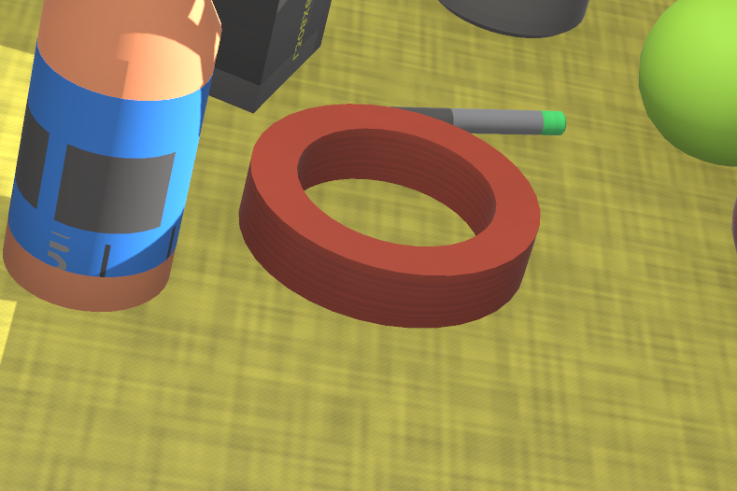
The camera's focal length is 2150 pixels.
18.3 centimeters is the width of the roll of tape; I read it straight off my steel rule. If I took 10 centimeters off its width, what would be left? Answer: 8.3 centimeters
